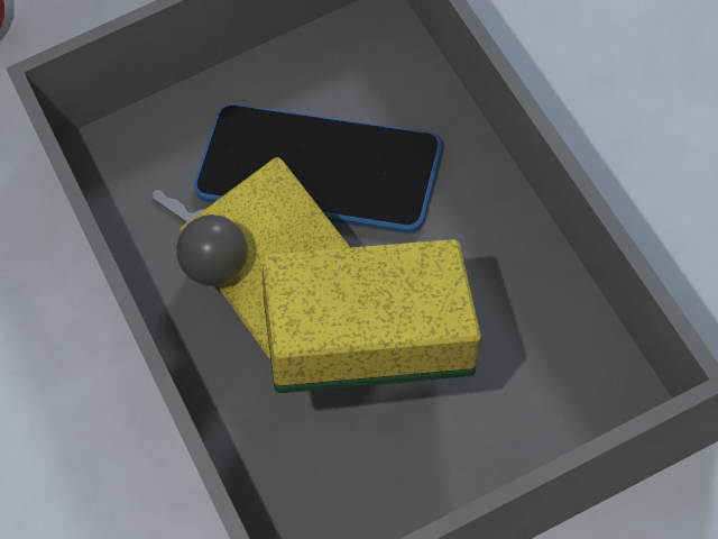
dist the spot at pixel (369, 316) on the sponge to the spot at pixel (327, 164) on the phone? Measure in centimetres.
roughly 17.2cm
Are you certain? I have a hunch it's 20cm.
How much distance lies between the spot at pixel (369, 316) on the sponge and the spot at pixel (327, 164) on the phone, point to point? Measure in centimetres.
roughly 17.2cm
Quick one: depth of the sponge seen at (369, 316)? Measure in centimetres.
roughly 79.4cm
